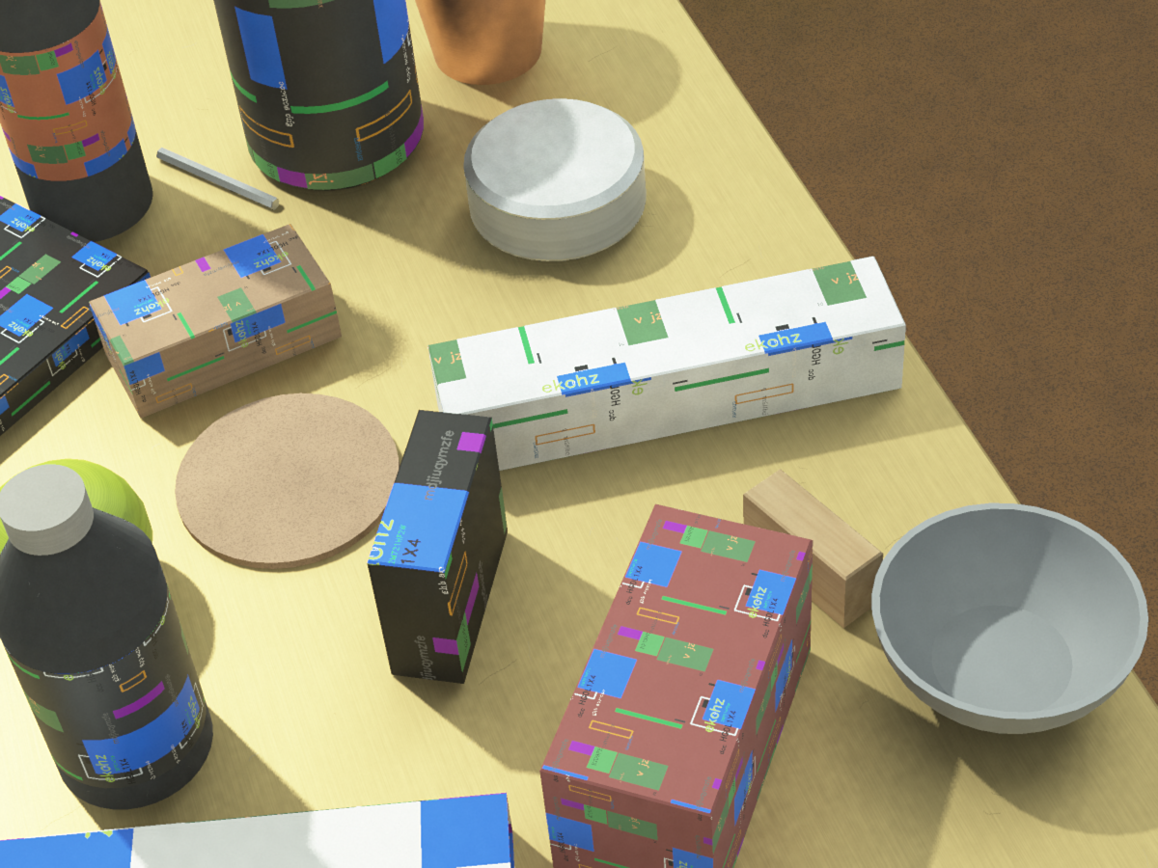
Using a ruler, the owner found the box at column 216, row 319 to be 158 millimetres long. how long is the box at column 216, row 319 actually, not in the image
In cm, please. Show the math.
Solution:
Actual span: about 15.8 cm (from the question)
There's nothing to calculate: the length is 15.8 cm.
